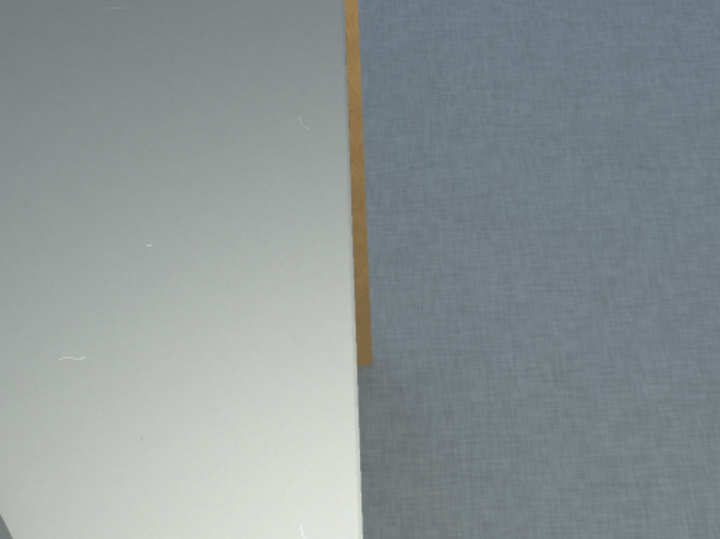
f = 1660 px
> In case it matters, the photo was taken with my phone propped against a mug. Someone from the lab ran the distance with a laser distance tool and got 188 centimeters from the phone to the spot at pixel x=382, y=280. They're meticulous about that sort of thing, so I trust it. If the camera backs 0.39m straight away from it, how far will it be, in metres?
2.27m
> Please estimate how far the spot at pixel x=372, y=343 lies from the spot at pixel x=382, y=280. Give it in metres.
Approx. 0.096m
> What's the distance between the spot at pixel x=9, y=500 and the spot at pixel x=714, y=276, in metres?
Approx. 1.223m
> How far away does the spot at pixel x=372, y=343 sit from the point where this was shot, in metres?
Approx. 1.814m
